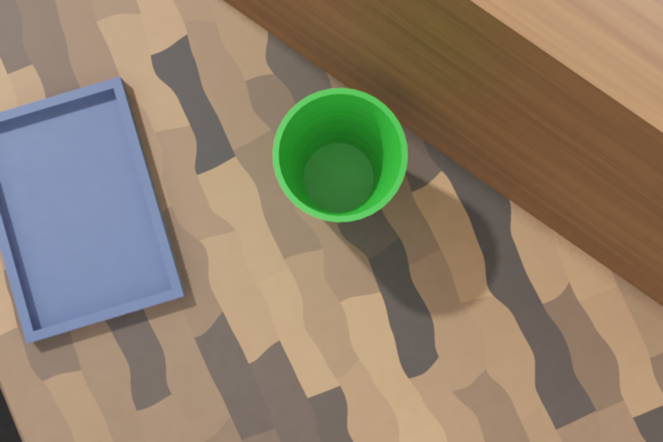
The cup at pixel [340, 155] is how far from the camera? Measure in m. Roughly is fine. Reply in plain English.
The camera is separated from the cup at pixel [340, 155] by 0.63 m.
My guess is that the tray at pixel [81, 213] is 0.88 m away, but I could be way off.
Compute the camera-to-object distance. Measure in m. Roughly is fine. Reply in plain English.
The tray at pixel [81, 213] sits 0.63 m from the camera.
